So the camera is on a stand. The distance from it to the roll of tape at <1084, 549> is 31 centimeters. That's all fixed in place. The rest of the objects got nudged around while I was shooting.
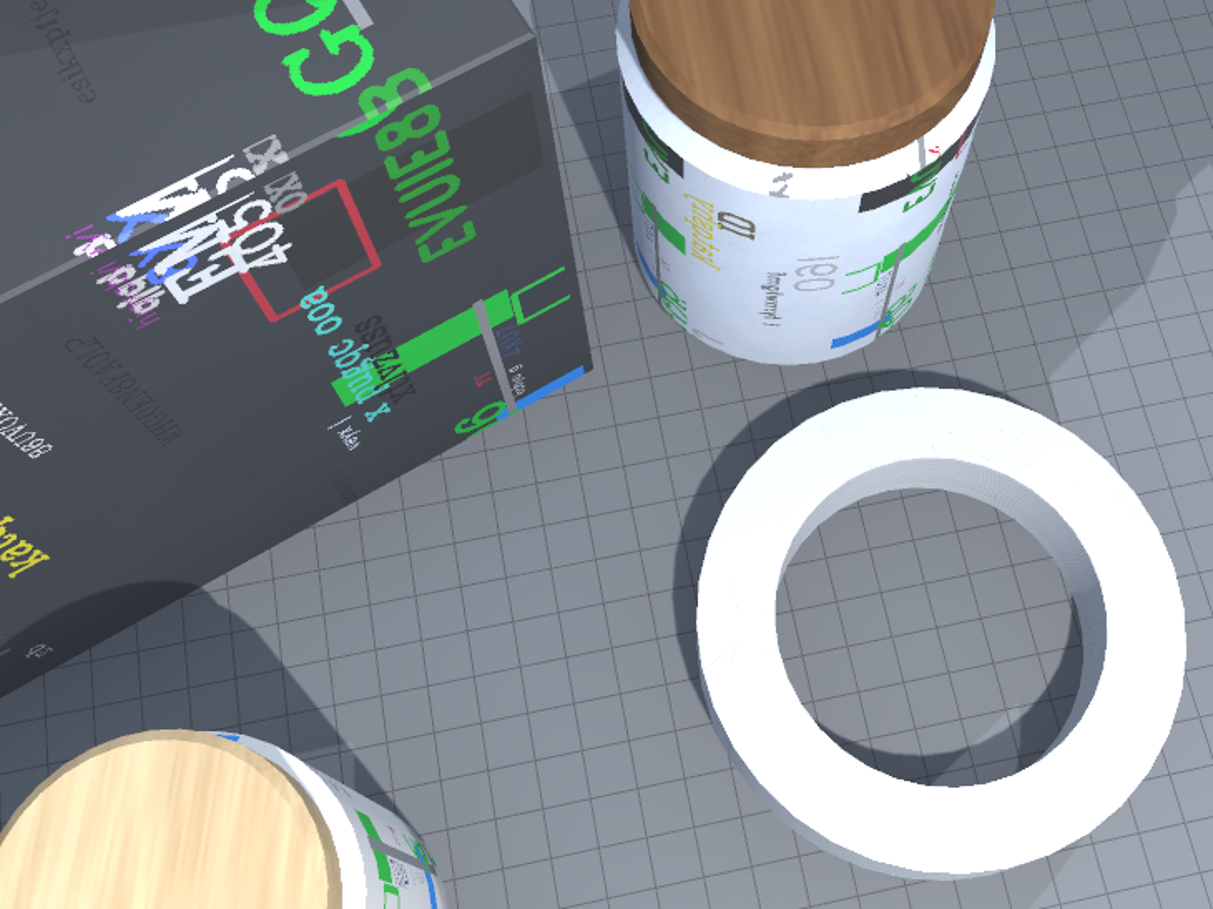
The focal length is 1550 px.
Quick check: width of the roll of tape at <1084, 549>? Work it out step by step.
Distance from the camera = 31.0 cm (from the question)
Edge pixels: (706, 701), (1171, 562)
Apparent size = √((1171 − 706)² + (701 − 562)²) = 485 px
Actual size = distance from the camera × apparent size / focal length = 31.0 × 485 / 1550 = 9.7 cm
